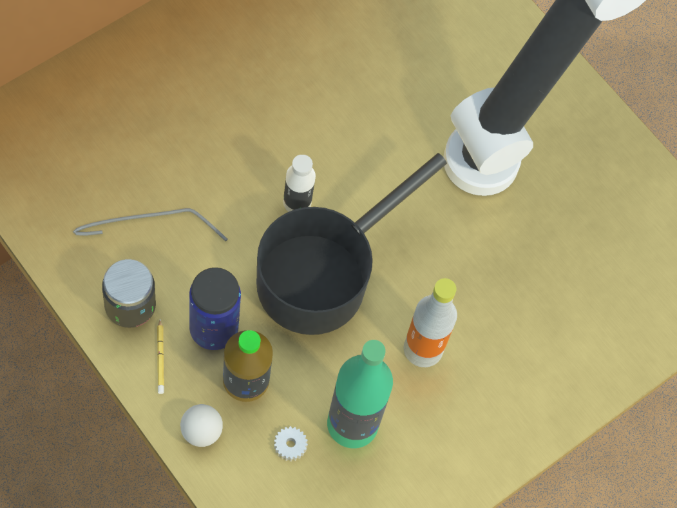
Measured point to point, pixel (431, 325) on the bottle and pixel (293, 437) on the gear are 0.26 m apart.
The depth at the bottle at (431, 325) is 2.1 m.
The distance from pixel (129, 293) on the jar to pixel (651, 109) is 1.32 m.
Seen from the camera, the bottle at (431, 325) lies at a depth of 2.1 m.
